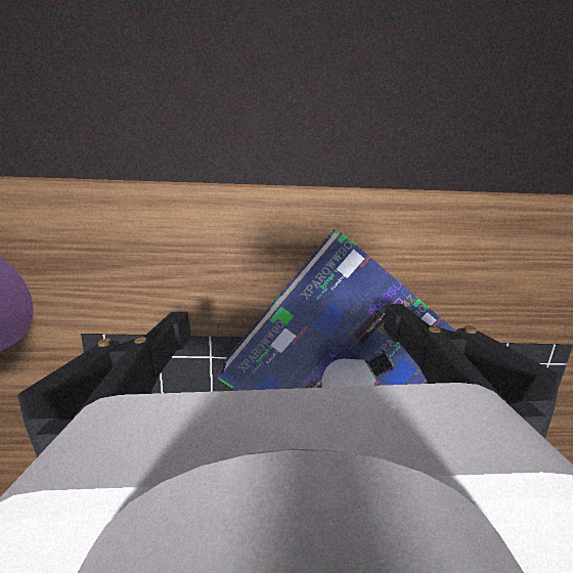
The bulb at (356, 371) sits 17 centimetres from the camera.
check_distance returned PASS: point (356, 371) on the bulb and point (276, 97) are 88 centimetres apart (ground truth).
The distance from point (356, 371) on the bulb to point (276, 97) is 88 centimetres.
